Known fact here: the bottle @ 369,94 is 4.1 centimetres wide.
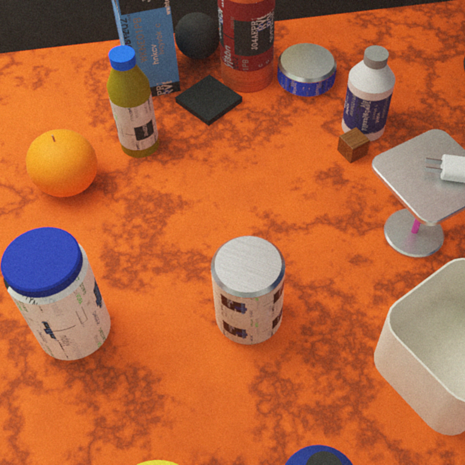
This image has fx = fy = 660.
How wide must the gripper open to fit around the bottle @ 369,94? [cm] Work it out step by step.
Real size ≈ 4.1 cm (from the question)
No estimate is needed, so the answer is 4.1 cm.
